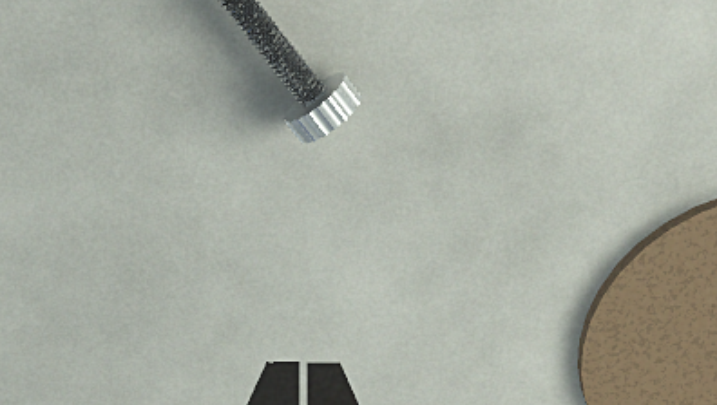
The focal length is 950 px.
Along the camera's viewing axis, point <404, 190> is 10.2 in out.
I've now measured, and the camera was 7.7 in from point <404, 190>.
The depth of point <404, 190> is 7.7 in.
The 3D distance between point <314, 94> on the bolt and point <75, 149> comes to 2 in.
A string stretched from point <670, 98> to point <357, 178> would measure 2.5 in.
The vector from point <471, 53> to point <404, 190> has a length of 1.2 in.
